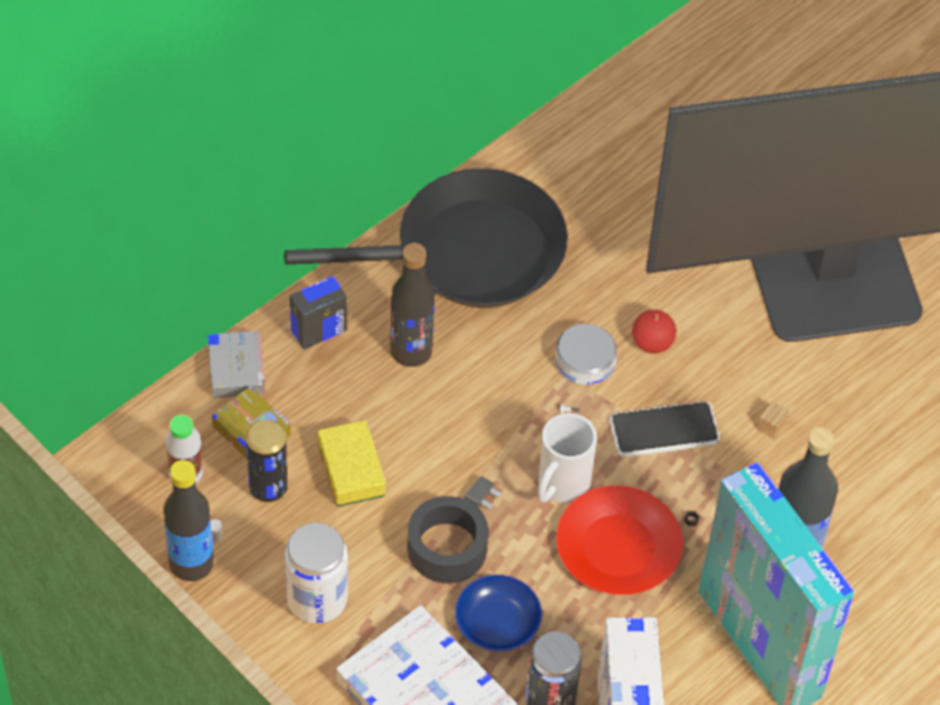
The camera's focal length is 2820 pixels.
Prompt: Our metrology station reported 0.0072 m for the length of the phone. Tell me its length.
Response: That 0.0072 m doesn't fit this picture. I'd estimate 0.14 m.

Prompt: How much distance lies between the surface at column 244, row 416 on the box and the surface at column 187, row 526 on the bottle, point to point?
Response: 0.27 m

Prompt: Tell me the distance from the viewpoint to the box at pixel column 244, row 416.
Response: 3.84 m

